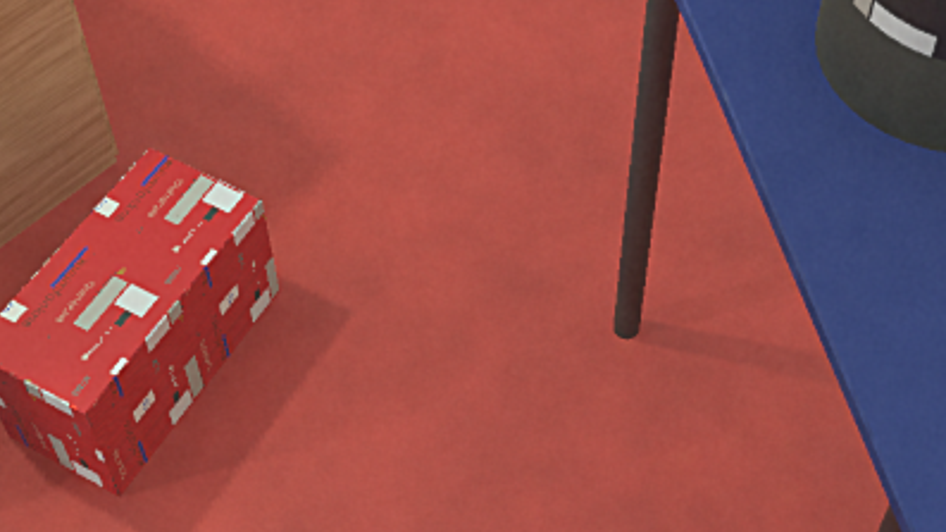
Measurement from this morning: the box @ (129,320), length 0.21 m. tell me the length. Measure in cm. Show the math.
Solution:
True span ≈ 21.0 cm (from the question)
Answer: 21.0 cm
